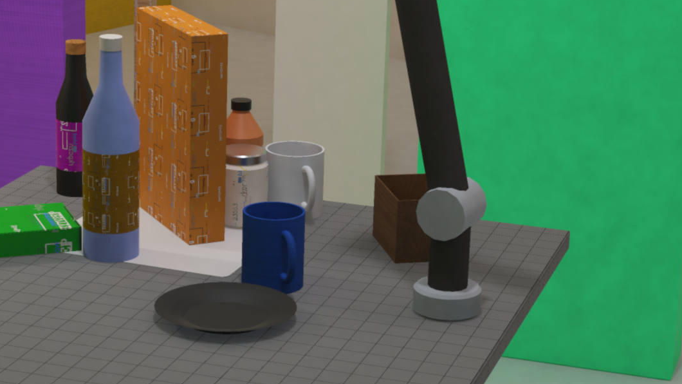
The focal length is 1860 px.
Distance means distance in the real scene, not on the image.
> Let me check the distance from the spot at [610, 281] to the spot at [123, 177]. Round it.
1.5 m
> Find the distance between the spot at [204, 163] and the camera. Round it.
2.6 m
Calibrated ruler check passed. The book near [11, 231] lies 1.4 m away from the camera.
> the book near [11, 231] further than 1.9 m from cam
Nope
